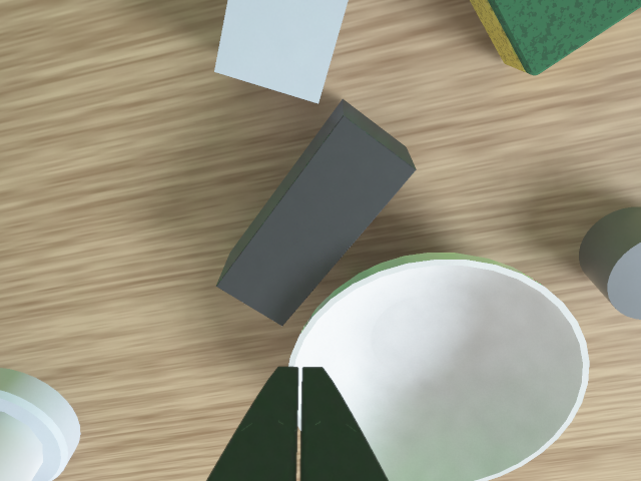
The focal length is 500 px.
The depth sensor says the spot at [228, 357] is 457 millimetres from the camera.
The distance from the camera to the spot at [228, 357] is 457 millimetres.
